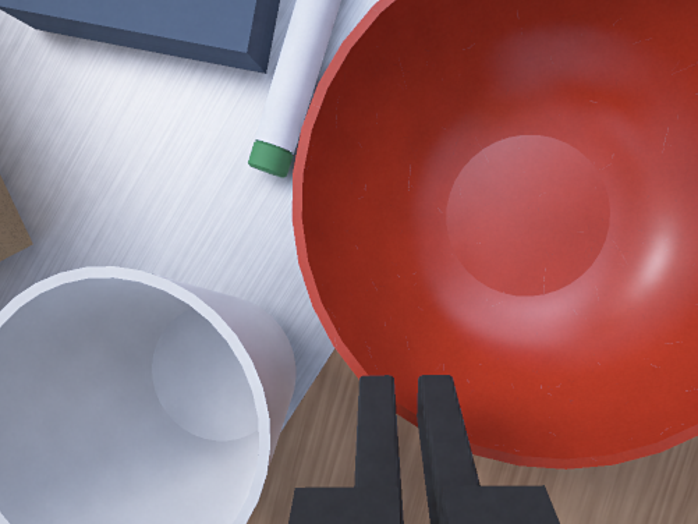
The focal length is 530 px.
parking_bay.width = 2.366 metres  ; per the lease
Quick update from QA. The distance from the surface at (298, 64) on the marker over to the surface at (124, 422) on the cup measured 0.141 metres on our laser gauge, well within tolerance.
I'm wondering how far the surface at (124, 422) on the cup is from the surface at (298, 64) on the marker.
Straight line: 0.141 metres.
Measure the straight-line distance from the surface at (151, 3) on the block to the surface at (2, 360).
I get 0.125 metres.
